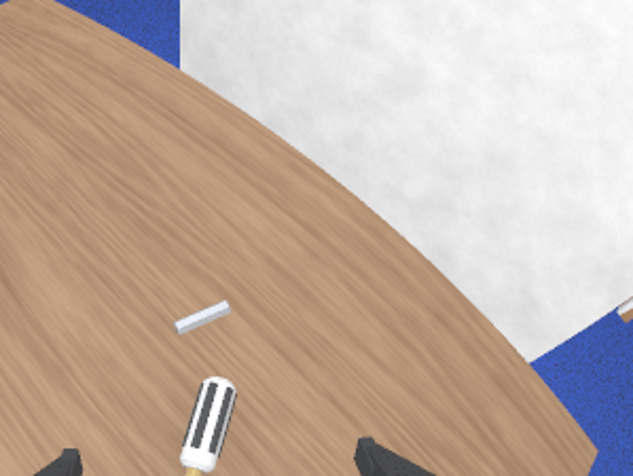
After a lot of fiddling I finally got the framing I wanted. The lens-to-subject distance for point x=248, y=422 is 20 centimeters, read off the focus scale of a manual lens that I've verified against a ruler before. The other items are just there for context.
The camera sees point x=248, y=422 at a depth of 20 centimeters.
